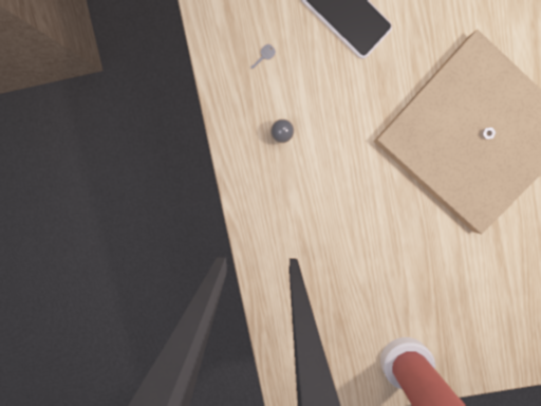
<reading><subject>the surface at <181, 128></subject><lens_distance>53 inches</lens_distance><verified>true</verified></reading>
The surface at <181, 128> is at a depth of 53 inches.
